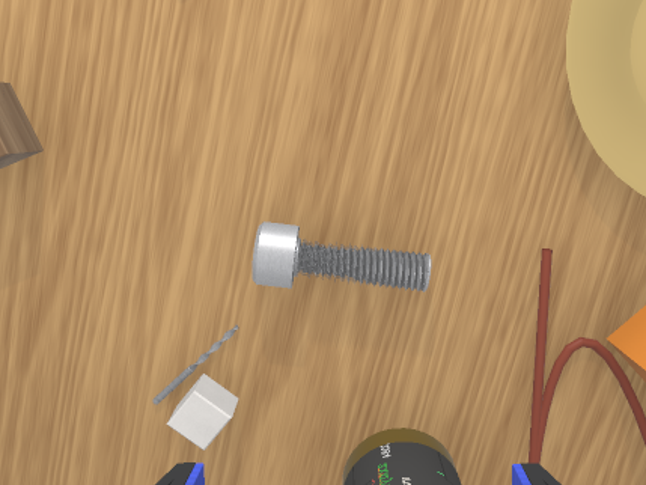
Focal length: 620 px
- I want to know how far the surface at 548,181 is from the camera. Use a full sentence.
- The depth of the surface at 548,181 is 31.2 centimetres.
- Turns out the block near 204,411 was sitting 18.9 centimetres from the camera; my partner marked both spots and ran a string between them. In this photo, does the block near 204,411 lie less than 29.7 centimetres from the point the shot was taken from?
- Yes.
